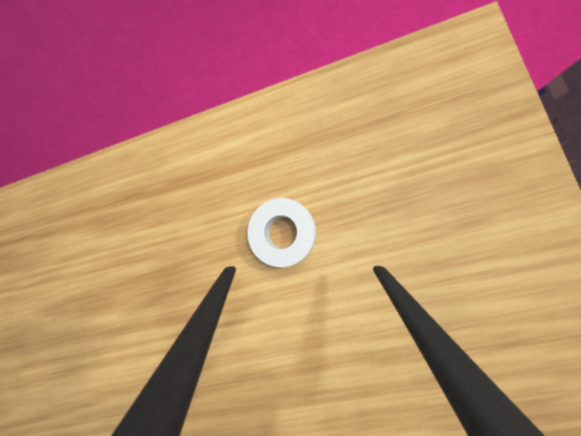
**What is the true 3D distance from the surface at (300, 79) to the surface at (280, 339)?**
Around 266 mm.

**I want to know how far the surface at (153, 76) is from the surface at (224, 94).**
Around 400 mm.

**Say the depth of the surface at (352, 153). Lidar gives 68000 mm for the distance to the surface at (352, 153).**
About 243 mm, going by the photo. Is 68000 mm a typo?

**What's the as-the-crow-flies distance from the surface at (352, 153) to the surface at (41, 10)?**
Around 2188 mm.

